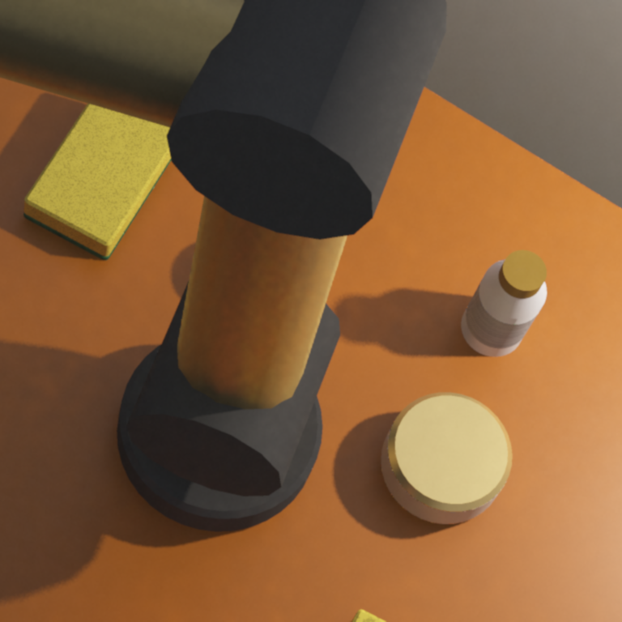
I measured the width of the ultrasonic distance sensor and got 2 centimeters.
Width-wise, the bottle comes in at 4 centimeters.
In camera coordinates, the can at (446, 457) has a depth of 145 centimeters.
